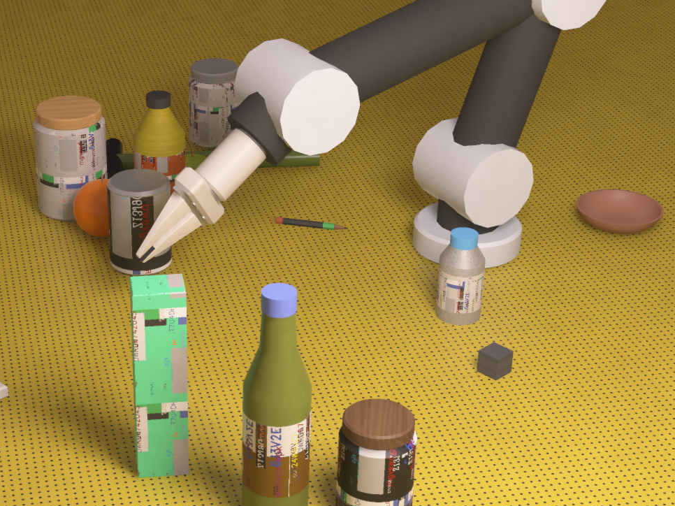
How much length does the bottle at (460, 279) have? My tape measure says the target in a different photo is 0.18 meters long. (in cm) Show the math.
Distance from the camera ≈ 165.4 cm
Endpoints: (456, 324), (465, 228)
Apparent span = √((465 − 456)² + (324 − 228)²) = 96 px
Focal length ≈ 1510 px
Actual span = distance from the camera × apparent span ÷ focal length = 165.4 × 96 ÷ 1510 = 10.5 cm
